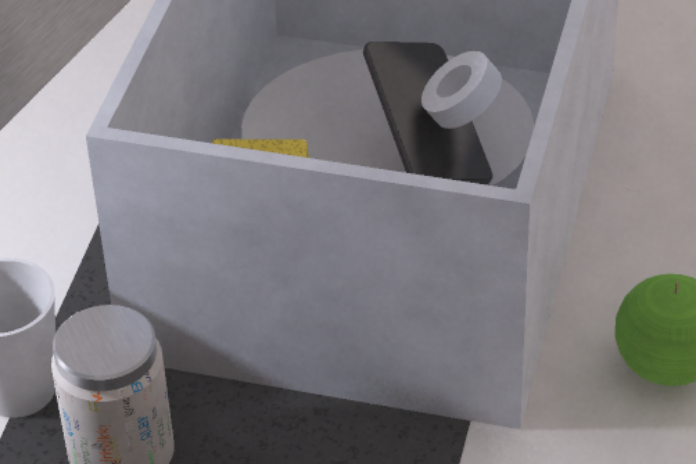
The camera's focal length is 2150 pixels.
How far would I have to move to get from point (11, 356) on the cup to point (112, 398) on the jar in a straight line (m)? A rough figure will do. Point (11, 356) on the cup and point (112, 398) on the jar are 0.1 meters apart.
0.1 meters
